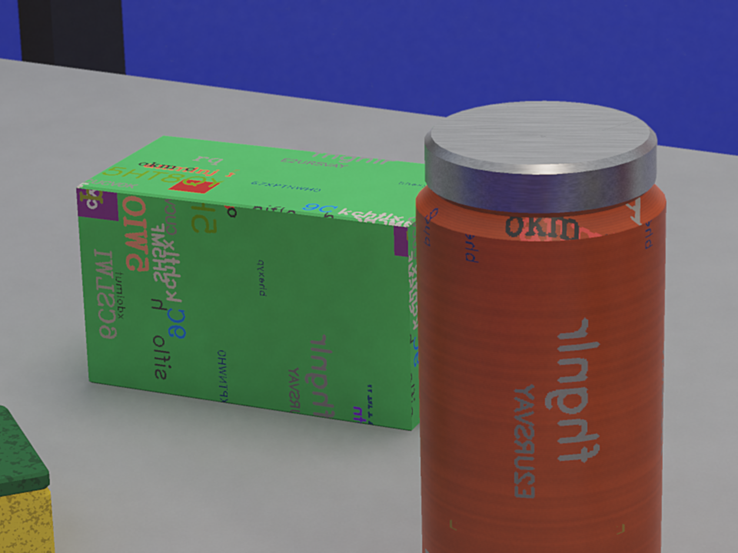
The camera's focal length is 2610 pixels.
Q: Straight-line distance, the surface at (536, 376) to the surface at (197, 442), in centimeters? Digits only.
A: 22.3
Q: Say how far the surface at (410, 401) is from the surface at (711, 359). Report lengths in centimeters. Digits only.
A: 12.9
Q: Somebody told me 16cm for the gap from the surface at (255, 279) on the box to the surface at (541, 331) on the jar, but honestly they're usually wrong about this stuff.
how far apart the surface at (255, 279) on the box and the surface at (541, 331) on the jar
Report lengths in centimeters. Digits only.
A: 22.6
